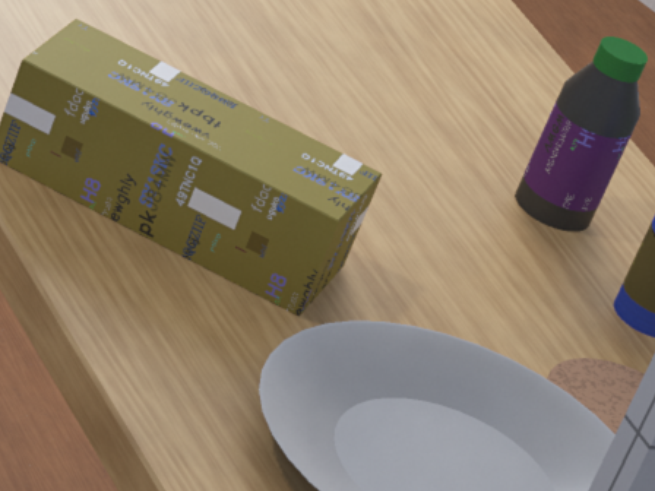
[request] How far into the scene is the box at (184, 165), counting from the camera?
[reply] about 1.76 m
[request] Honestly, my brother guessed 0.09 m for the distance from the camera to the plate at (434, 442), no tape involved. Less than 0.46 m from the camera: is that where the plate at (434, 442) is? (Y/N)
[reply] N
